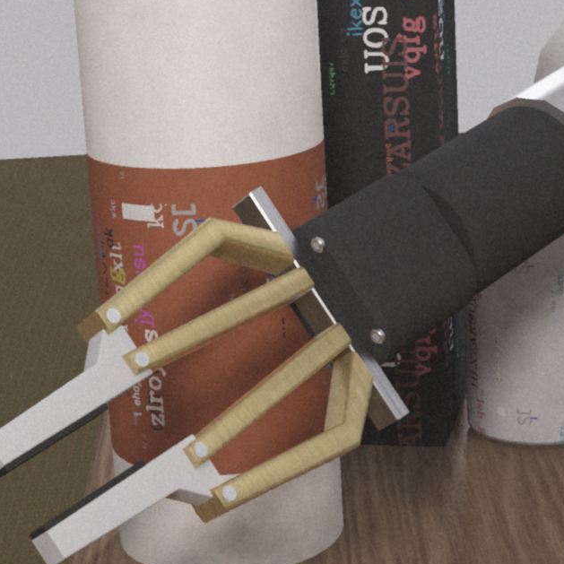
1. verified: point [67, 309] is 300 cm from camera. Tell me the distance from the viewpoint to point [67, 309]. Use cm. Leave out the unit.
300
